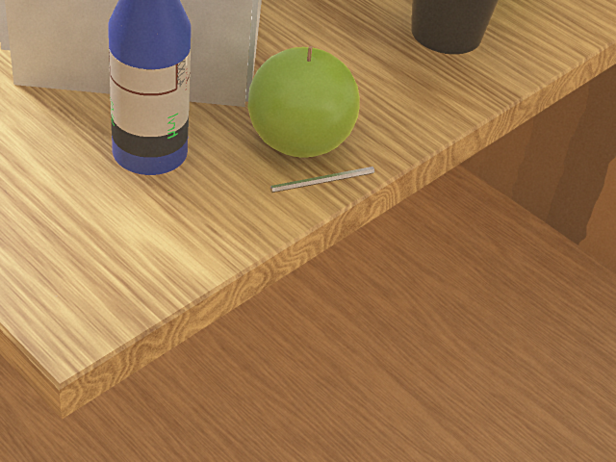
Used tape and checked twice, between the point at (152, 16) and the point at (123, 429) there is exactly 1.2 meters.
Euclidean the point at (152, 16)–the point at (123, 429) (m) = 1.2
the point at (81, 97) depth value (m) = 0.895
